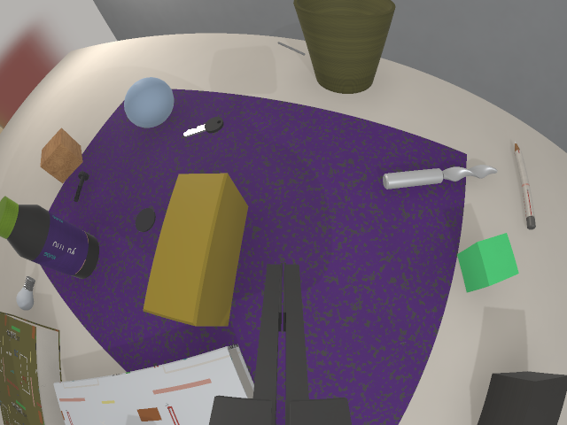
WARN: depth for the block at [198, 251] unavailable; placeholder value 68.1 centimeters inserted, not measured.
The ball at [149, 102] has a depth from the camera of 20.7 centimeters.
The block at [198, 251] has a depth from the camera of 12.6 centimeters.
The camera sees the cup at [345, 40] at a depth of 16.3 centimeters.
